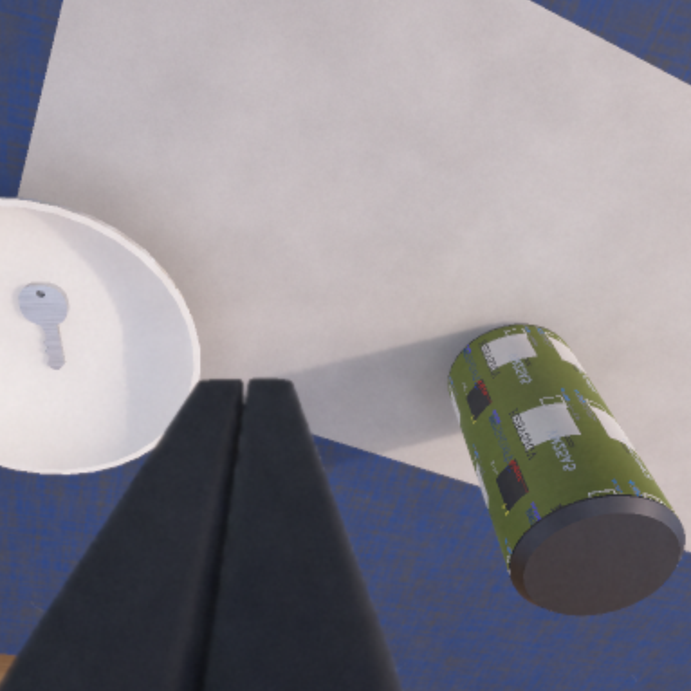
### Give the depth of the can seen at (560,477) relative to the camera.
I'd say 25.4 cm.

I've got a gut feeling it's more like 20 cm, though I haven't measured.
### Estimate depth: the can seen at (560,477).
Its depth is about 25.4 cm.

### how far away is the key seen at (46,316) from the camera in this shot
Looks like 31 cm.

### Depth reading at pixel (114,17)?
24.7 cm or so.

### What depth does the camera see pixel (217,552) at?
Its depth is about 7.7 cm.

